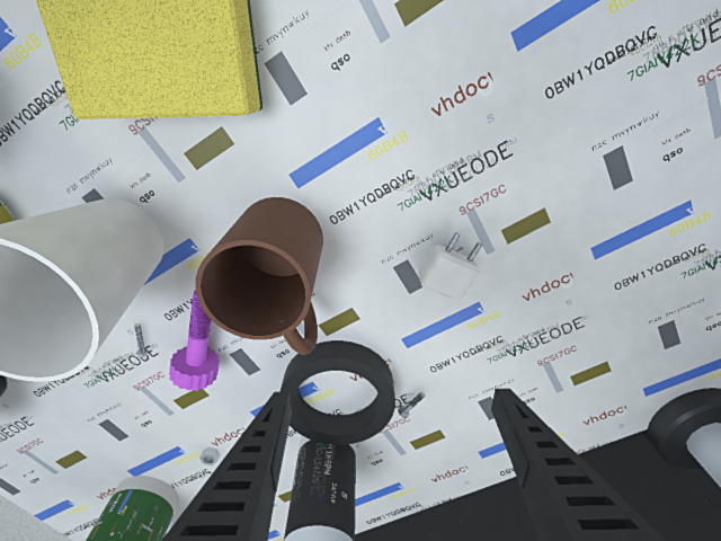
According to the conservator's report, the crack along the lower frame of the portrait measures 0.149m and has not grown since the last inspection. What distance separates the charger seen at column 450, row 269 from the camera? The charger seen at column 450, row 269 sits about 0.287m away.
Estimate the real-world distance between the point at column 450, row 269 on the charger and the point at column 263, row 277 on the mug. It's about 0.141m.
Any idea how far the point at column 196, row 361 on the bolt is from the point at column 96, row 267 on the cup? Around 0.13m, point to point.
